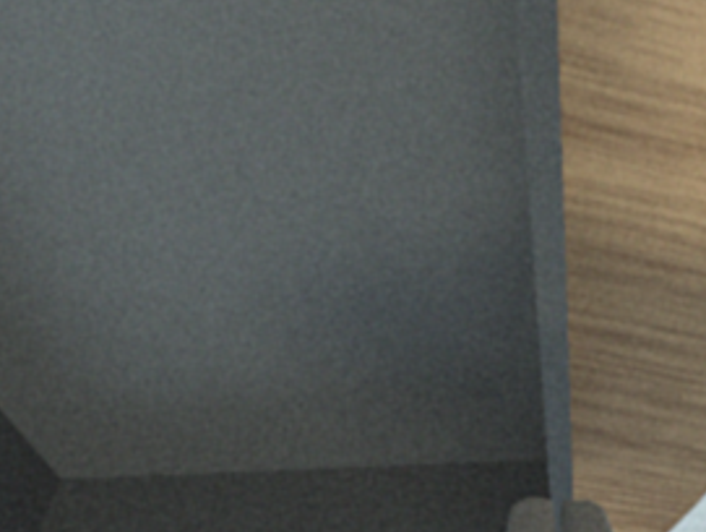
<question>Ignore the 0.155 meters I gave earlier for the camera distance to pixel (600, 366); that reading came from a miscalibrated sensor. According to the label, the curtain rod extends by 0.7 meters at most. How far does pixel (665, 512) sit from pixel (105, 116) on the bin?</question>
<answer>approximately 0.239 meters</answer>
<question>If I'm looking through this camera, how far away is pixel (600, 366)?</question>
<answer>approximately 0.239 meters</answer>
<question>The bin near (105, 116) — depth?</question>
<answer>approximately 0.192 meters</answer>
